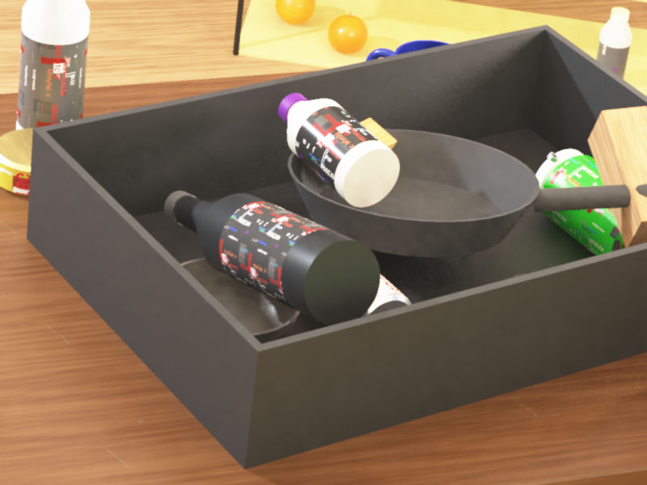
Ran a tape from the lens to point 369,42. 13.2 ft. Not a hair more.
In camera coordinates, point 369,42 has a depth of 13.2 ft.
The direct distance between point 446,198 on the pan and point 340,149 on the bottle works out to 0.5 ft.
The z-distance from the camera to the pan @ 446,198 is 7.5 ft.
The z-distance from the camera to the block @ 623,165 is 7.3 ft.
